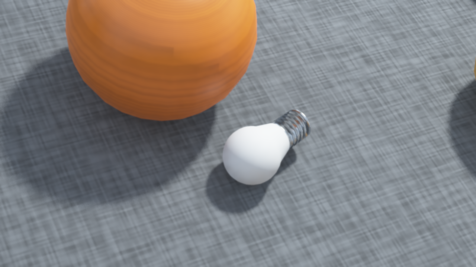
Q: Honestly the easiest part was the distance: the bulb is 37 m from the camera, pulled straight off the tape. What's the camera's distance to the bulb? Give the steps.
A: 37 m can't be right, so I'll go by the picture.
Real size: about 1.9 cm
Edge pixels: (248, 126), (281, 159)
Apparent size = sqrt((281 - 248)^2 + (159 - 126)^2) = 47 px
Focal length: about 910 px
Distance = focal length * real size / apparent size = 910 * 1.9 / 47 = 36.8 cm
